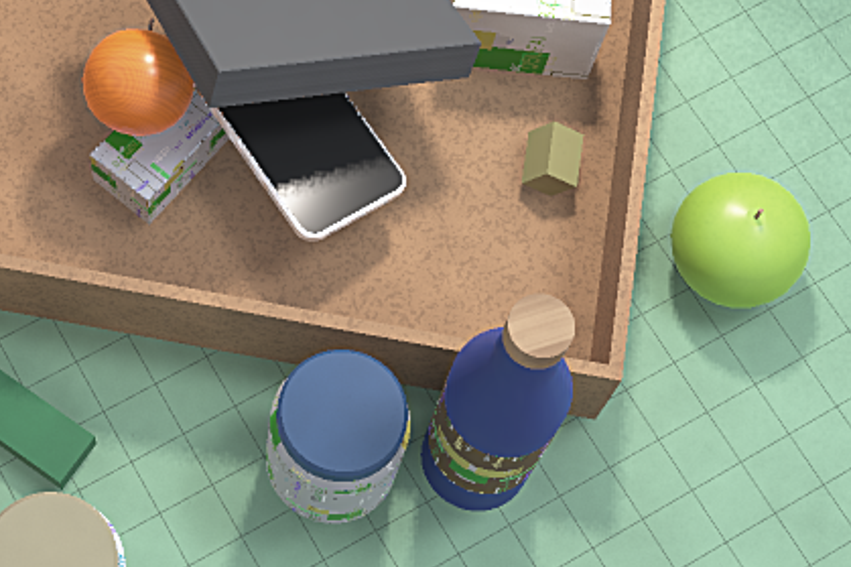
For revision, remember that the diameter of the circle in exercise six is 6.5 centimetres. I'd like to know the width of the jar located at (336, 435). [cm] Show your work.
Distance ~ 100.4 cm
Edges: (271, 426), (405, 446)
Size in pixels = sqrt((405 - 271)**2 + (446 - 426)**2) = 135 px
Focal length ~ 2000 px
Physical size = distance * size in pixels / focal length = 100.4 * 135 / 2000 = 6.8 cm
